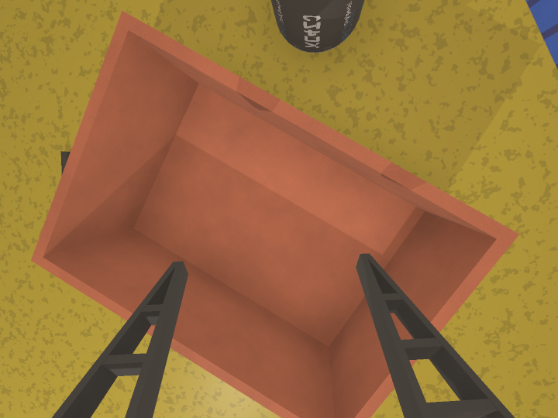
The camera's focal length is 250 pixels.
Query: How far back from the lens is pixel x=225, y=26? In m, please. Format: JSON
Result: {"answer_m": 0.208}
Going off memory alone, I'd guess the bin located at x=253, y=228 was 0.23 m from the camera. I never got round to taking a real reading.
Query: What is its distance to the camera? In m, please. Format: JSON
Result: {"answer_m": 0.228}
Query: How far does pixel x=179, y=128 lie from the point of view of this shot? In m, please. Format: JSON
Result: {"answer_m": 0.223}
